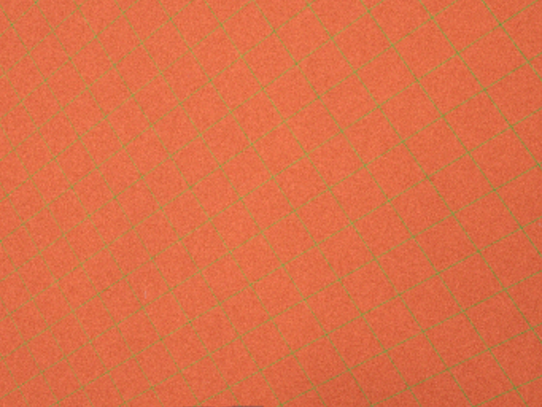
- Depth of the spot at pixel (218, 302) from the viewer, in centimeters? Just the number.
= 15
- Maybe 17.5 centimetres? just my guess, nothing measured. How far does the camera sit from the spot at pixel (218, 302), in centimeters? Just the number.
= 15
